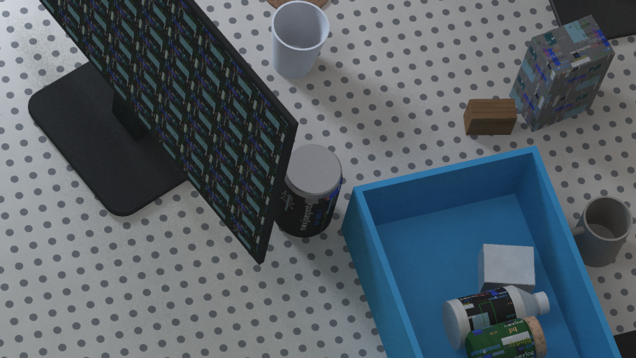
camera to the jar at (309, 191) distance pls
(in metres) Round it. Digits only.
3.1
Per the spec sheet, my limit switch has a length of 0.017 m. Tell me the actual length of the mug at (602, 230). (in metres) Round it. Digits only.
0.1
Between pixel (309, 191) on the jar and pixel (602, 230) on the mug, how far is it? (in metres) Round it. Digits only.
0.4
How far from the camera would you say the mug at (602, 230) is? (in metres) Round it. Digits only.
3.3
